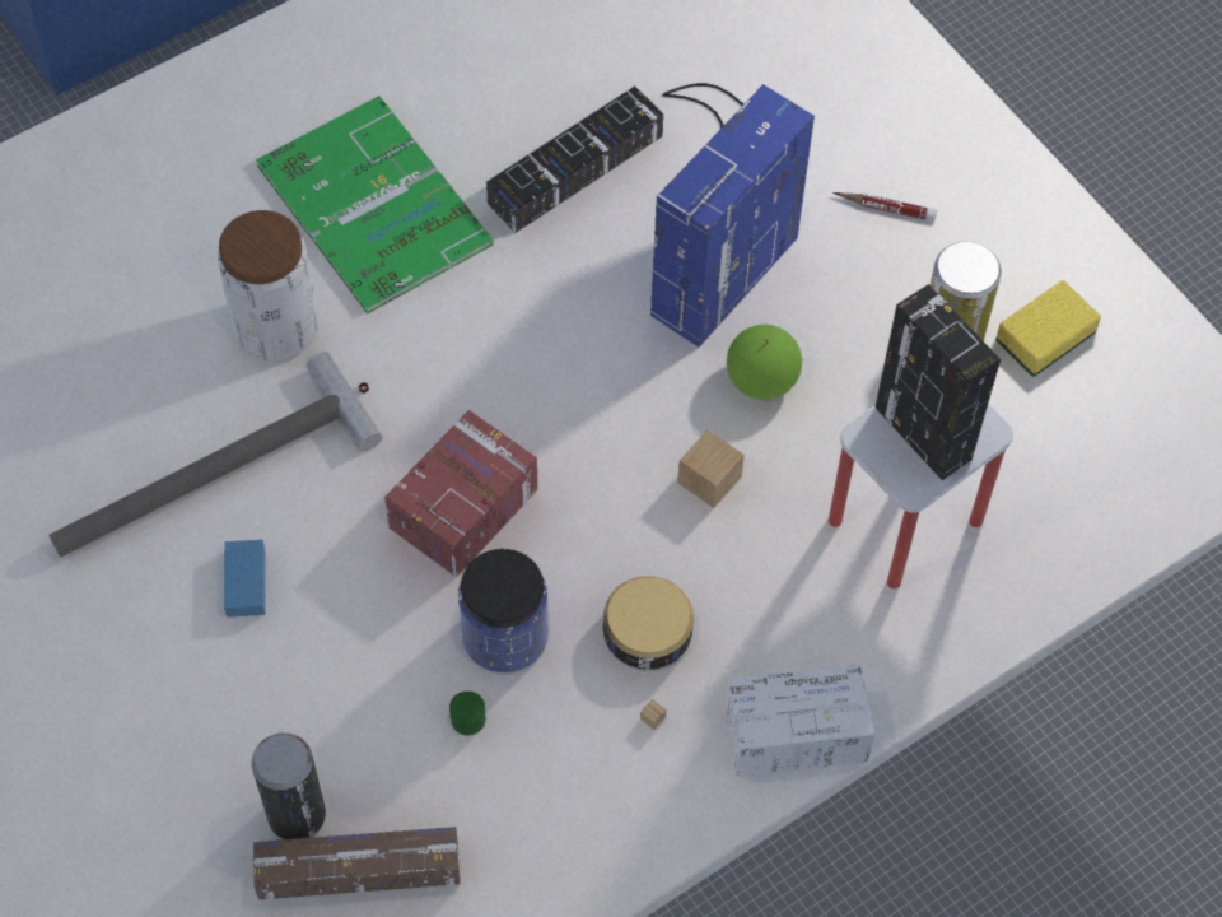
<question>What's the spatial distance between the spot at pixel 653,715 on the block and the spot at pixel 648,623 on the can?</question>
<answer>0.09 m.</answer>
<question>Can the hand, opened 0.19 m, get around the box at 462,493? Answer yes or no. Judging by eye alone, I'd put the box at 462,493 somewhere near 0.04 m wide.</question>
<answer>Yes.</answer>
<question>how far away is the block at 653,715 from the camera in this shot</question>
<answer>2.25 m.</answer>
